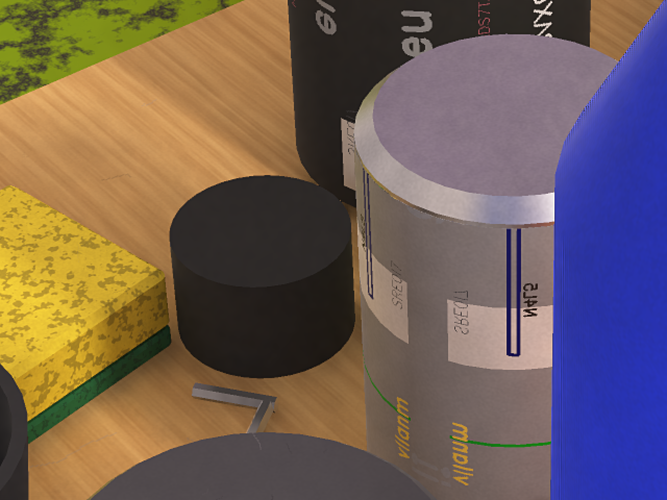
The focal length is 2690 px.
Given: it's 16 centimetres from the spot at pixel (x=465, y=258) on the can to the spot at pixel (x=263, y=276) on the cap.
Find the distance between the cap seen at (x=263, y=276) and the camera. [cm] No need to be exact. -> 82 centimetres
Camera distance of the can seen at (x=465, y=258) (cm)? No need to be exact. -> 67 centimetres
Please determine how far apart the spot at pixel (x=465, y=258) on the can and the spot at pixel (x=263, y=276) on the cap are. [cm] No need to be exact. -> 16 centimetres
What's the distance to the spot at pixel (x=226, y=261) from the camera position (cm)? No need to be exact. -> 82 centimetres
